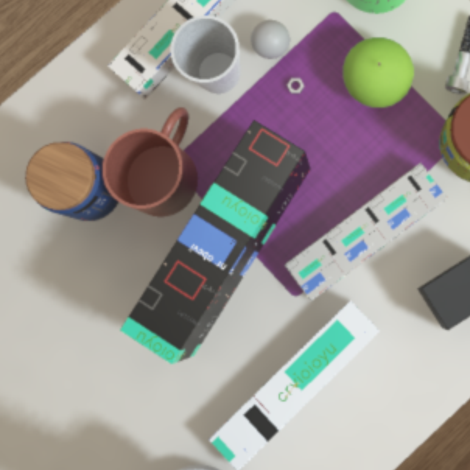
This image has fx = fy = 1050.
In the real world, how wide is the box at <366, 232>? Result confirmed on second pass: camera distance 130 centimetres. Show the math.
Distance from the camera = 130.0 cm (given)
Edge pixels: (352, 213), (379, 249)
Size in the image = sqrt((379 - 352)^2 + (249 - 213)^2) = 45 px
Actual size = distance from the camera * size in the image / focal length = 130.0 * 45 / 1050 = 5.6 cm
